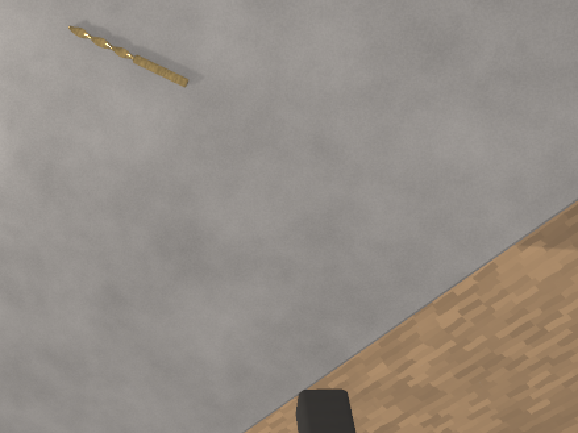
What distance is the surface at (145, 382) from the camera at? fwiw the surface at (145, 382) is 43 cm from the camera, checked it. 43 cm.
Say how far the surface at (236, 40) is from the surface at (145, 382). 22.7 cm.
